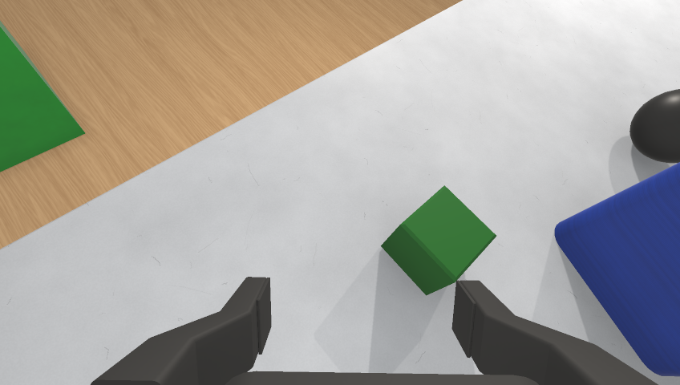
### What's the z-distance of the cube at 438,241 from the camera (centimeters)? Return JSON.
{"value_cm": 17}

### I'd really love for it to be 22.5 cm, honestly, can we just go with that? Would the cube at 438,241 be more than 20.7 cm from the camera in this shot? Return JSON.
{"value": false}

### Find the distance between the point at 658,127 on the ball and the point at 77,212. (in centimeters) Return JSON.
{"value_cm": 38.9}

